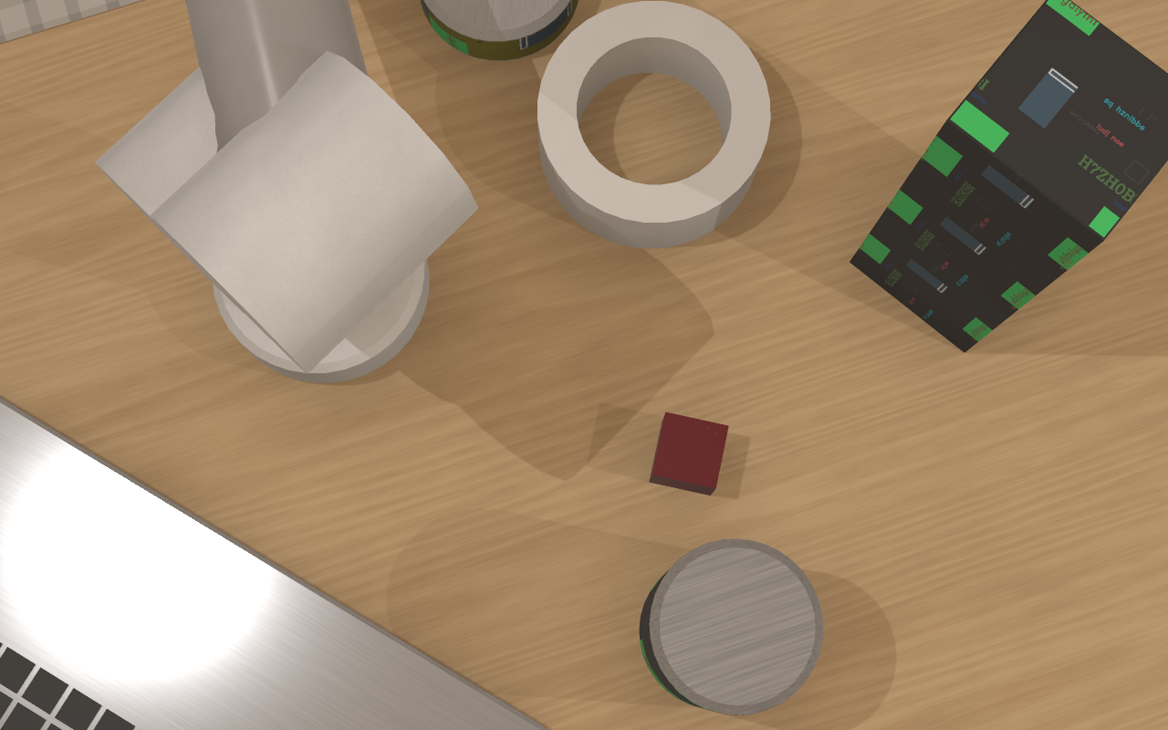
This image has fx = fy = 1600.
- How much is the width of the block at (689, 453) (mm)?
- 32 millimeters
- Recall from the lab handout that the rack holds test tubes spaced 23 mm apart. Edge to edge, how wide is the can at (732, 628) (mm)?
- 76 millimeters
